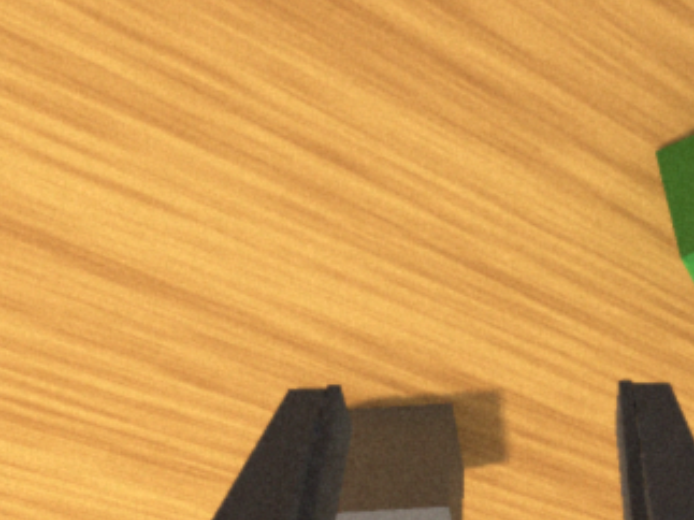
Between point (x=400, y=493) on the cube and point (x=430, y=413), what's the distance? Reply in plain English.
Estimated: 3.4cm.
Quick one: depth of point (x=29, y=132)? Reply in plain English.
It's roughly 24.9cm from the lens.
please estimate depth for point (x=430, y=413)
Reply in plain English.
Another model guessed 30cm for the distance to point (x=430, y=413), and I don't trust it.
I'd say 30.7cm.
